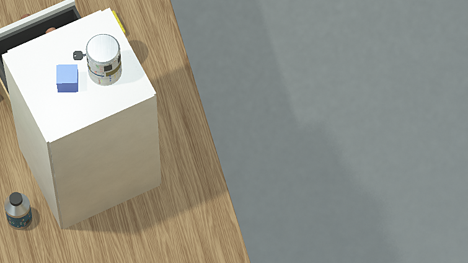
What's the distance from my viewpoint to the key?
16.4 feet.
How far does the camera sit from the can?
16 feet.
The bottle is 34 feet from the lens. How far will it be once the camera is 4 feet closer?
30 feet.
